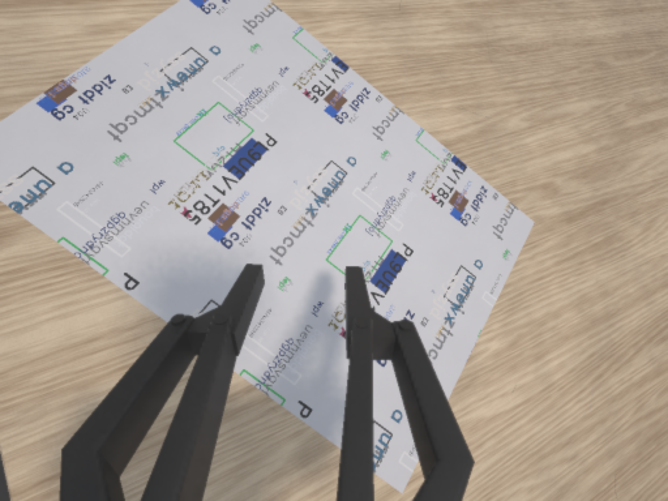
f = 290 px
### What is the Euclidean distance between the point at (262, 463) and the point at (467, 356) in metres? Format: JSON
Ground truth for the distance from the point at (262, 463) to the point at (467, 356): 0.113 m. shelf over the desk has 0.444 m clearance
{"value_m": 0.113}

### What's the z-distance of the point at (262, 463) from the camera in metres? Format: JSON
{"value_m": 0.126}

